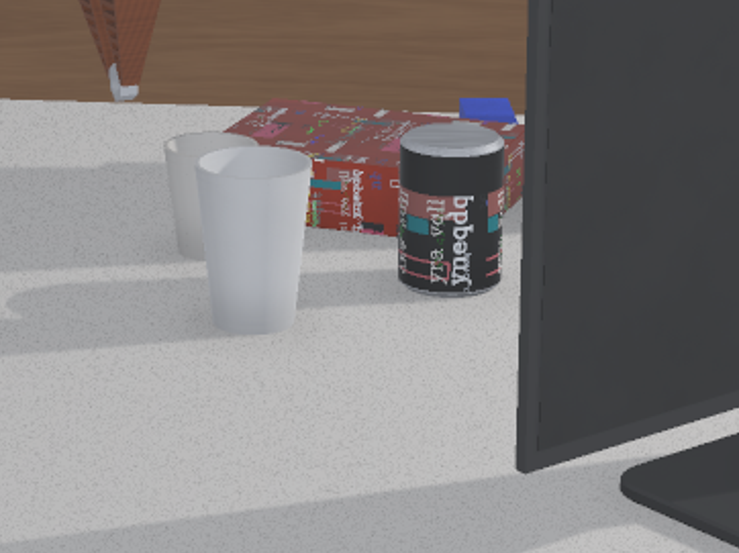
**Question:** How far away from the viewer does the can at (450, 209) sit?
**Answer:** Its depth is about 2.17 meters.

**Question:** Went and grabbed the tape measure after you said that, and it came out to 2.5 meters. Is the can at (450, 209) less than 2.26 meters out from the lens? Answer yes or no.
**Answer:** No

